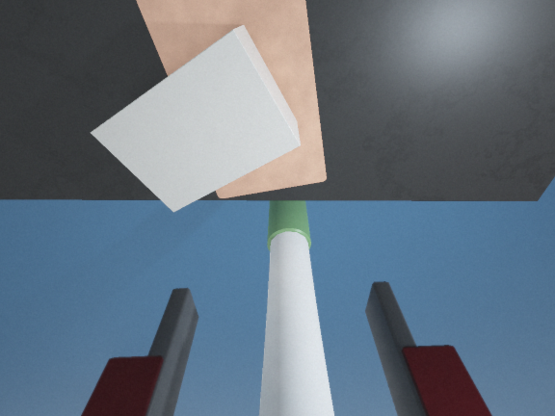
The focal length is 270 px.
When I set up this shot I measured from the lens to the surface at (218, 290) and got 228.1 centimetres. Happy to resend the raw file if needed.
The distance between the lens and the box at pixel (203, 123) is 43.4 centimetres.
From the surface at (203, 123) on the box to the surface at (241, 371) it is 350.5 centimetres.
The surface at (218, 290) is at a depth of 228.1 centimetres.
